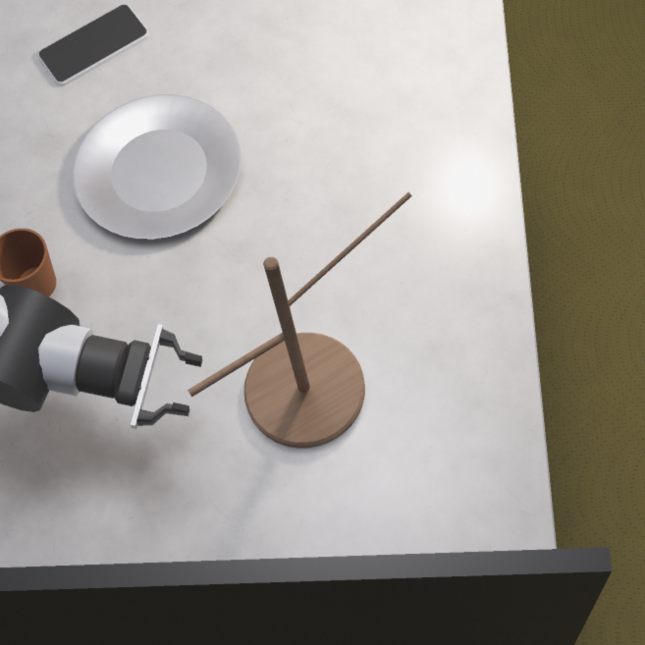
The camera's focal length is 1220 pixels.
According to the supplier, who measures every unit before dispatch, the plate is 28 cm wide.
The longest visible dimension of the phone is 19 cm.
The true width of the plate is 28 cm.
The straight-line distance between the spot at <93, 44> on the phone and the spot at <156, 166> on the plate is 29 cm.
